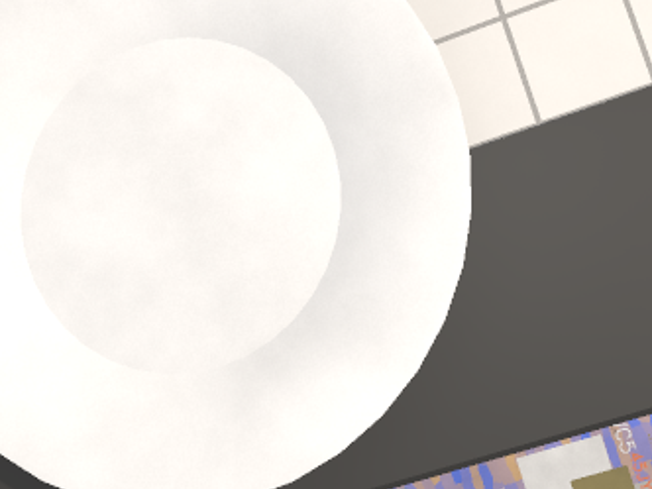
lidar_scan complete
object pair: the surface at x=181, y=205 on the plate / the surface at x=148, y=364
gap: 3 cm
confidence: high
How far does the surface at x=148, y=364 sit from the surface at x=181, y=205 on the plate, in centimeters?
3 cm
